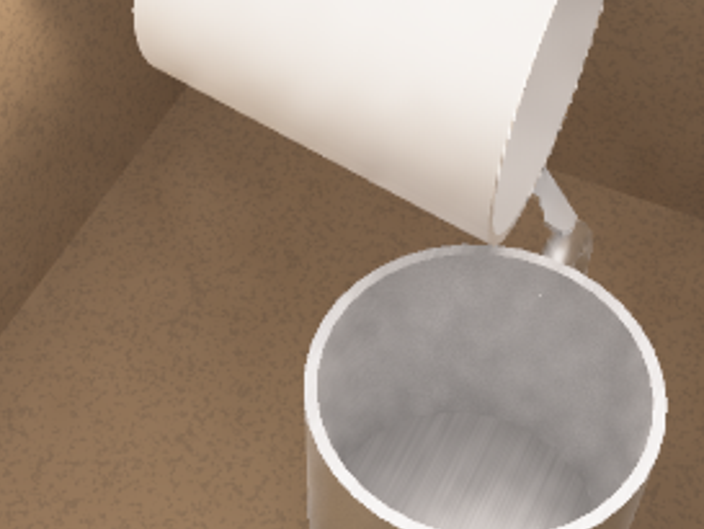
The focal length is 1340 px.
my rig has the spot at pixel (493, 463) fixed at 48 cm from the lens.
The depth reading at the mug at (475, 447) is 48 cm.
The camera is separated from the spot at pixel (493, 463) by 48 cm.
